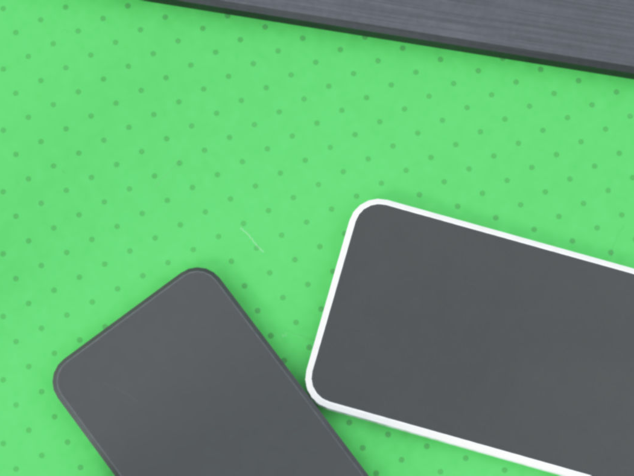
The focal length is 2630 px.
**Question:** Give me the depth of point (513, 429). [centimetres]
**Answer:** 89.5

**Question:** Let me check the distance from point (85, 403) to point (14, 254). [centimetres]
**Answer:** 6

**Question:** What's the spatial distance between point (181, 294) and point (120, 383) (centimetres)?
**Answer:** 3.7

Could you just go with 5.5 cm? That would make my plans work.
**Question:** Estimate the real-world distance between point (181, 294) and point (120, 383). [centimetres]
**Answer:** 3.7

